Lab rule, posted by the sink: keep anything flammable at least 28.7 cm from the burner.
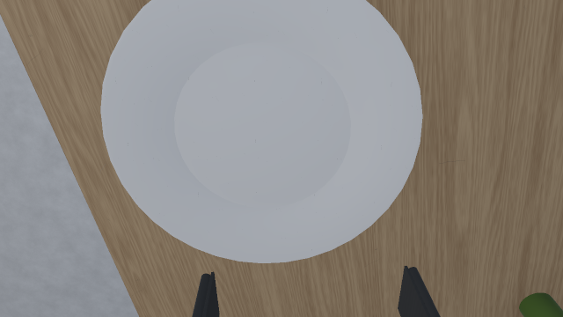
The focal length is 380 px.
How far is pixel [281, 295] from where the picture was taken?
41.4 cm
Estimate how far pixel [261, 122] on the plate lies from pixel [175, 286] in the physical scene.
21.4 cm
